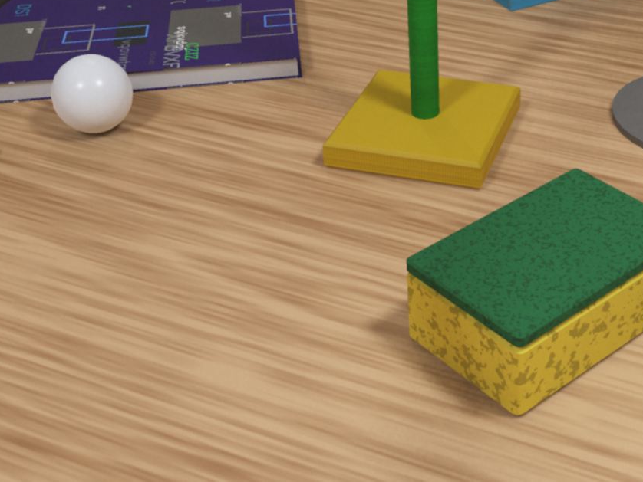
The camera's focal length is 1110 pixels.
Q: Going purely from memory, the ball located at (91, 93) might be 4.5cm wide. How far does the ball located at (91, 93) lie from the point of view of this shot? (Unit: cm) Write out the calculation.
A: Physical size ≈ 3.8 cm
Opposite edges: (63, 65), (120, 121)
Size in pixels = √((120 − 63)² + (121 − 65)²) = 80 px
Depth = focal length × physical size / size in pixels = 1110 × 3.8 / 80 = 52.7 cm
